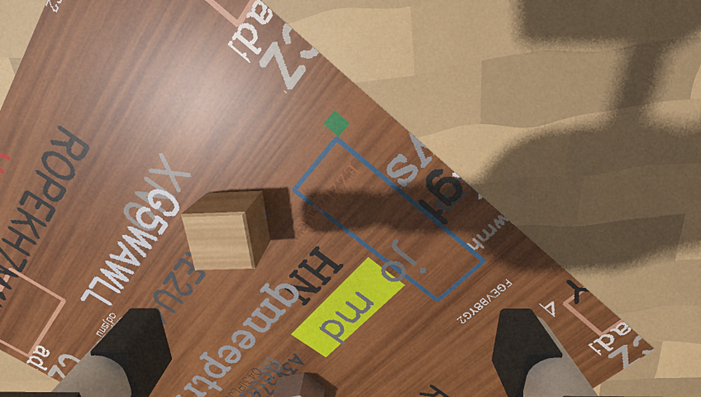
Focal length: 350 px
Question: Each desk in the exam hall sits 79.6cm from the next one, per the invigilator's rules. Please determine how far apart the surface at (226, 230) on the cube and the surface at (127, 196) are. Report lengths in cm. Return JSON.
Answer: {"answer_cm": 7.1}

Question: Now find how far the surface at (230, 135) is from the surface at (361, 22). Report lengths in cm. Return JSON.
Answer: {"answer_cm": 8.1}

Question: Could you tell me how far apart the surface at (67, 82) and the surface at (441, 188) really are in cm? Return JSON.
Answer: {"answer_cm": 18.9}

